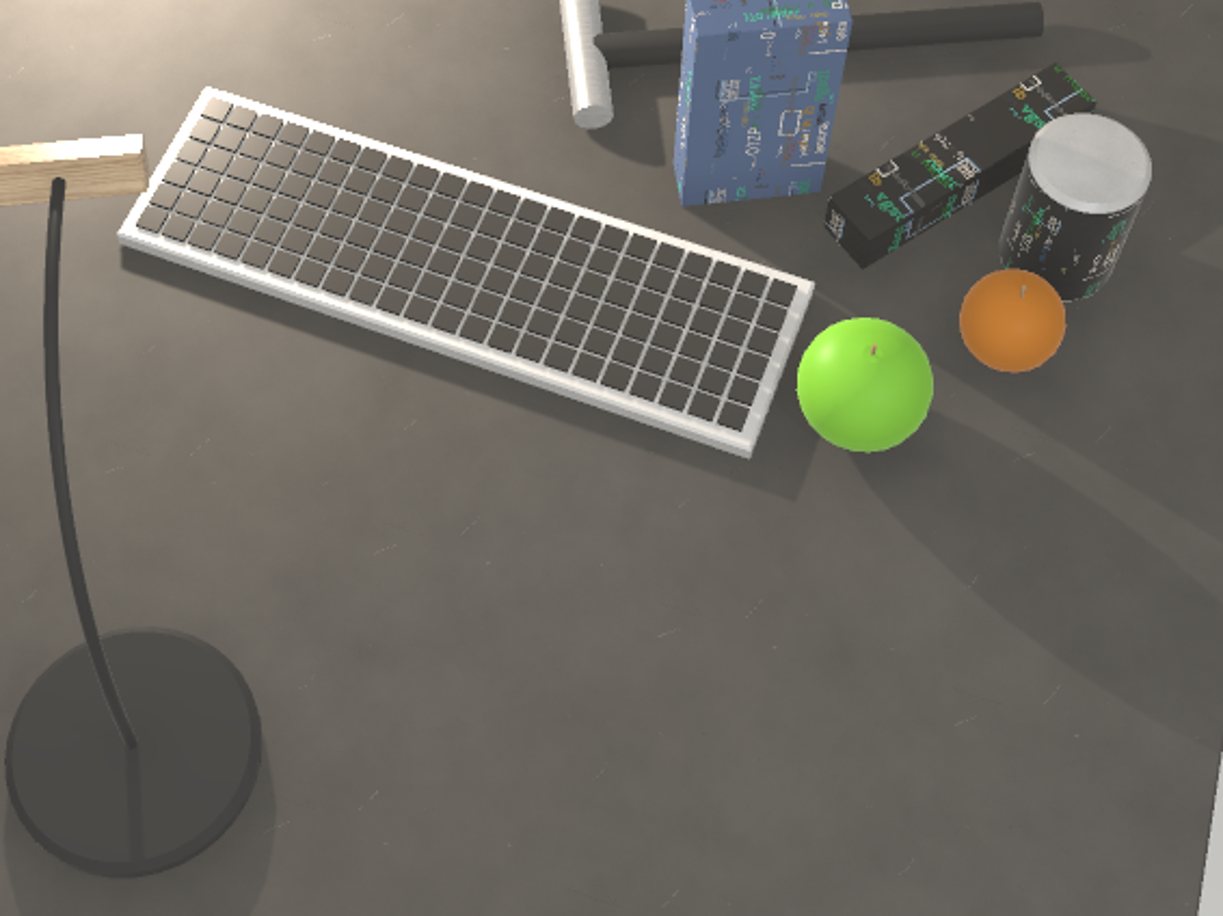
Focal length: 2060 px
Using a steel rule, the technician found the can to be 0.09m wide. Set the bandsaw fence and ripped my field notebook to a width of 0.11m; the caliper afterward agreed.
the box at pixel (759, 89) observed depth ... 1.64m.
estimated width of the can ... 0.09m.
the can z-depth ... 1.6m.
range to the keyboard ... 1.71m.
